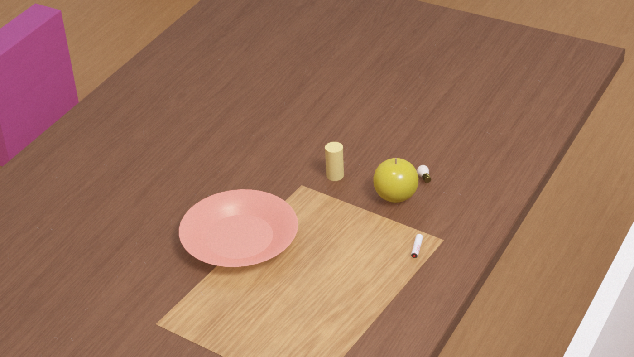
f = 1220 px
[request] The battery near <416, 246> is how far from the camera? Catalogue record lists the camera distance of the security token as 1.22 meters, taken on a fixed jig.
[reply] It's about 1.81 meters away.
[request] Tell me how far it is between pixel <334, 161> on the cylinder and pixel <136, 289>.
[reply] Just about 0.38 meters.
